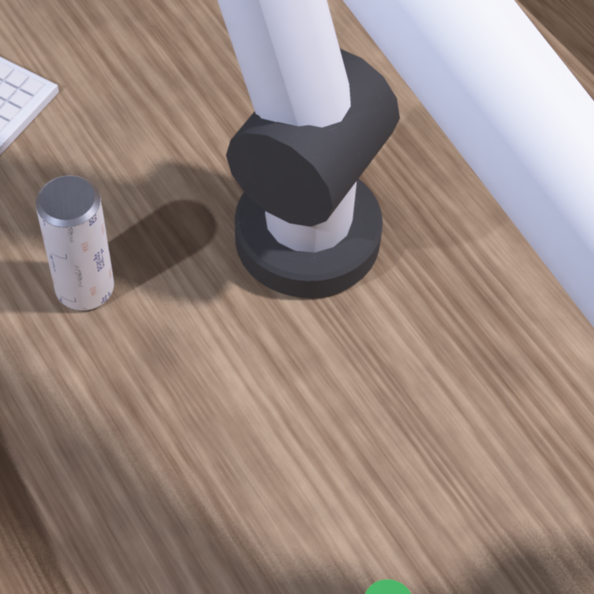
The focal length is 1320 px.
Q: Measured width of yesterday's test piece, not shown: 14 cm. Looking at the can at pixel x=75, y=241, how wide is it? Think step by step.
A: Distance from the camera ≈ 110.2 cm
Opposite edges: (45, 248), (106, 237)
Span in pixels = √((106 − 45)² + (248 − 237)²) = 62 px
Physical span = distance from the camera × span in pixels / focal length = 110.2 × 62 / 1320 = 5.2 cm
